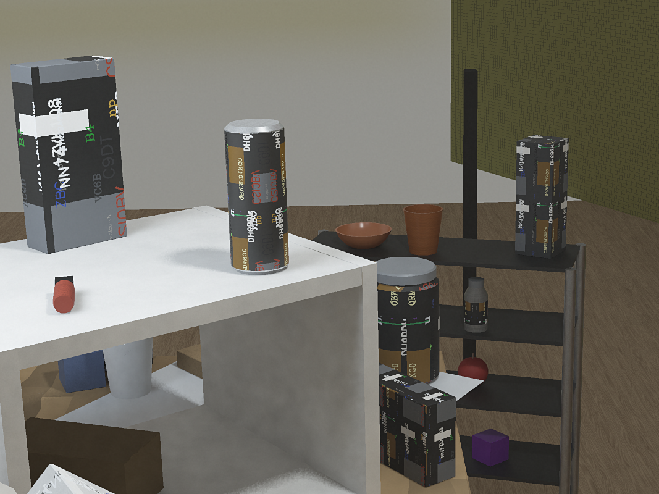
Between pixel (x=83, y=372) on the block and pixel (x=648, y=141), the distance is 428.6cm.
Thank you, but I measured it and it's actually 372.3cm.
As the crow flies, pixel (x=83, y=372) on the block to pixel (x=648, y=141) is 372.3cm.
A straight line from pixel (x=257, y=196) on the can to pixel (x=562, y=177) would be 115.2cm long.
